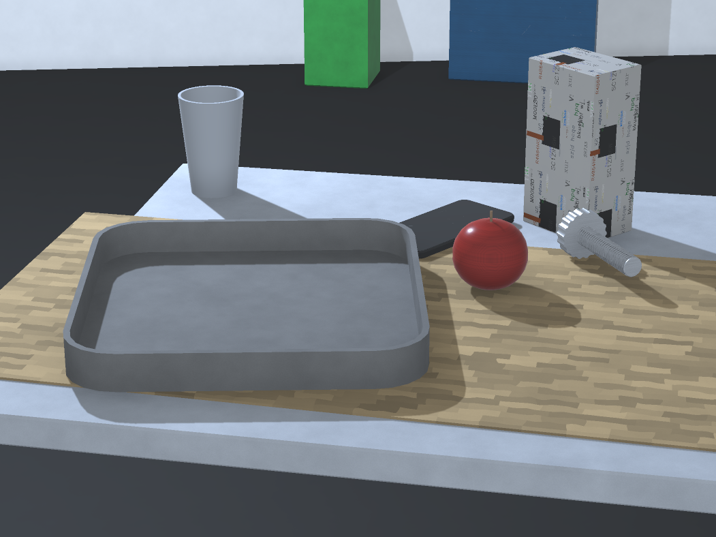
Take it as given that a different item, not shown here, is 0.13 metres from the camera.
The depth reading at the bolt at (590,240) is 1.68 metres.
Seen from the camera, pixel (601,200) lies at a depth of 1.74 metres.
